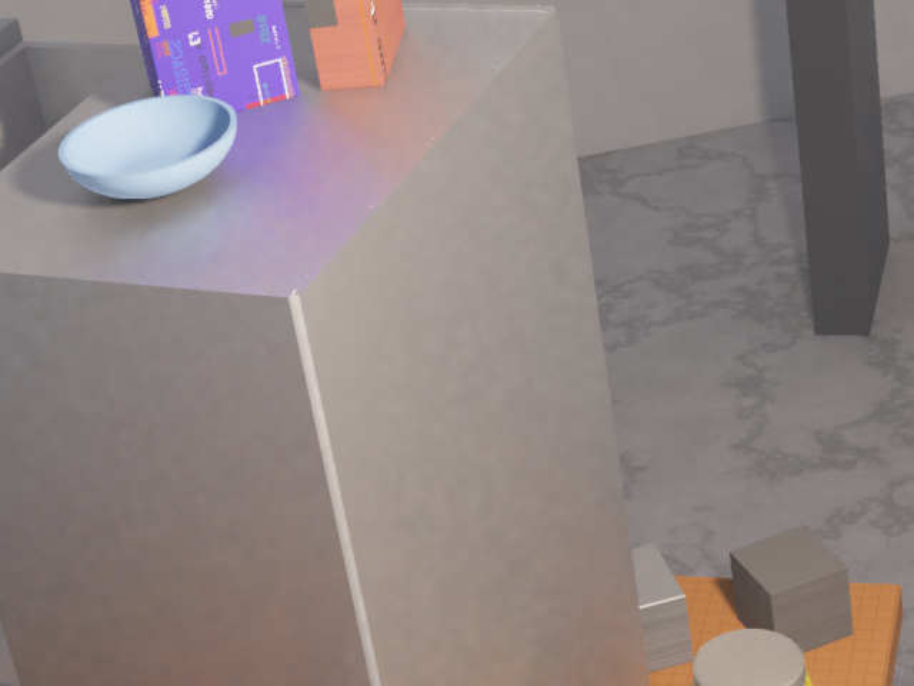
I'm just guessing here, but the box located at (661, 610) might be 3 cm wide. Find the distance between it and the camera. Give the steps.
True size ≈ 3.3 cm
Opposite edges: (639, 609), (686, 603)
Size in the image = √((686 - 639)² + (609 - 603)²) = 47 px
Focal length ≈ 2340 px
Depth = focal length · true size / size in the image = 2340 · 3.3 / 47 = 164.3 cm
